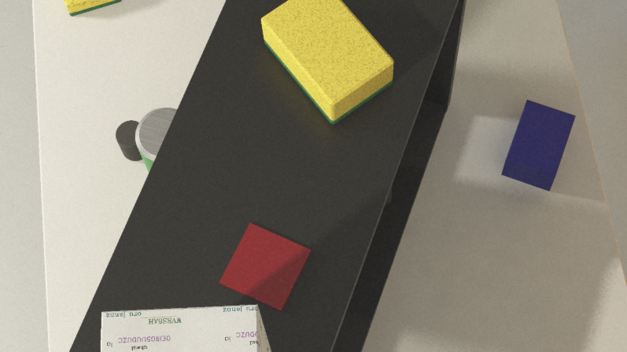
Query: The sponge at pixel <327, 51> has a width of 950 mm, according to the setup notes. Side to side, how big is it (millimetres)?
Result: 950 mm can't be right. It looks like about 65 mm.
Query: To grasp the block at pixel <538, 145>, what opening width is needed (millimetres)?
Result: 48 mm
